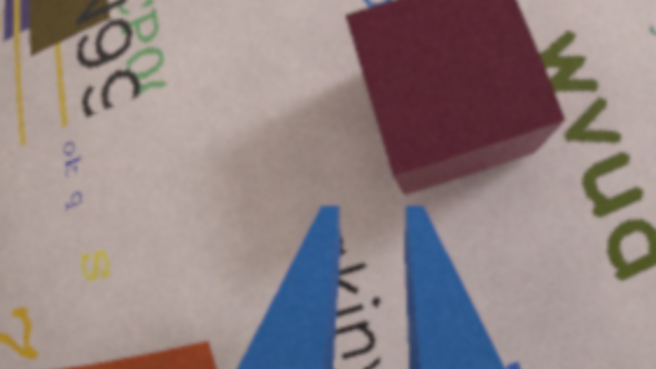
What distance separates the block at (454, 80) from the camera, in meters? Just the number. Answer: 0.13
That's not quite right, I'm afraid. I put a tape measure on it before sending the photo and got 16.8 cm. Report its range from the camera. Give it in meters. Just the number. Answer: 0.168
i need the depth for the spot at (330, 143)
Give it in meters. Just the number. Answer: 0.234
